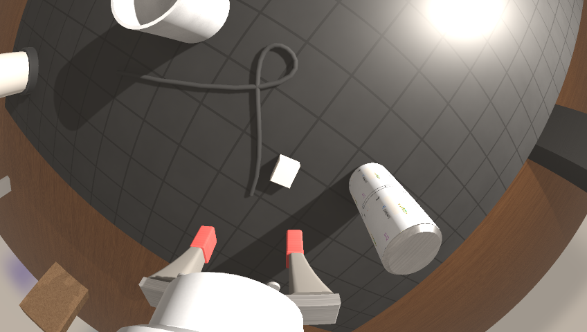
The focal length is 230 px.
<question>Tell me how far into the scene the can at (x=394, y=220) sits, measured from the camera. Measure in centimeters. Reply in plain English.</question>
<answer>The can at (x=394, y=220) sits about 16.2cm away.</answer>
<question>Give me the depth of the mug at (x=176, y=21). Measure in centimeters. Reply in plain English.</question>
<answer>13.7cm, roughly.</answer>
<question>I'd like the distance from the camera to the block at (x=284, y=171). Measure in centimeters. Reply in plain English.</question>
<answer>Roughly 25.4cm.</answer>
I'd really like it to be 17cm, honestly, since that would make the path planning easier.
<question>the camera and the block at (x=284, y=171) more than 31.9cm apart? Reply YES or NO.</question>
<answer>NO</answer>
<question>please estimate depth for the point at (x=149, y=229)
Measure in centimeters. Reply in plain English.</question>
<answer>Its depth is about 30.7cm.</answer>
